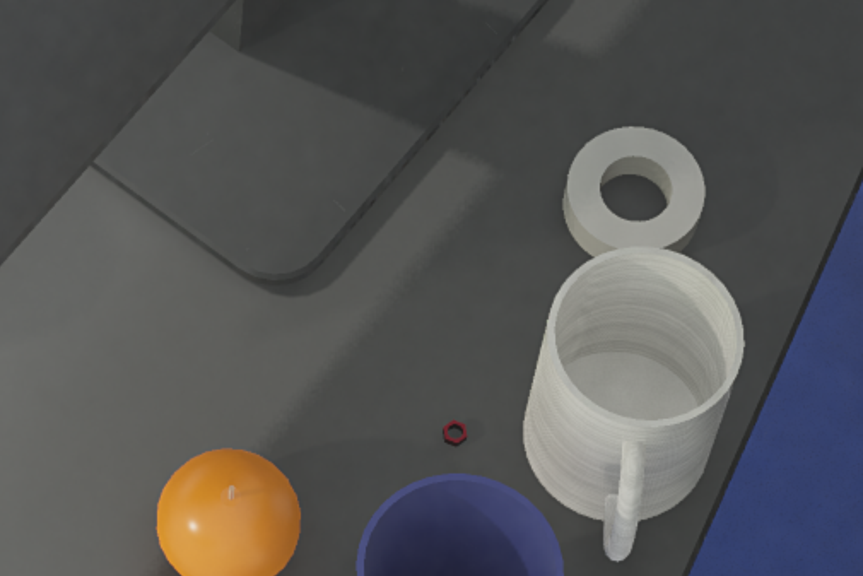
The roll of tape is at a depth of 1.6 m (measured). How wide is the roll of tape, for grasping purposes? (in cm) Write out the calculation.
Depth ≈ 160.0 cm (given)
Edges: (565, 195), (703, 186)
Span in pixels = √((703 − 565)² + (195 − 186)²) = 138 px
Focal length ≈ 4820 px
Physical span = depth × span in pixels / focal length = 160.0 × 138 / 4820 = 4.6 cm
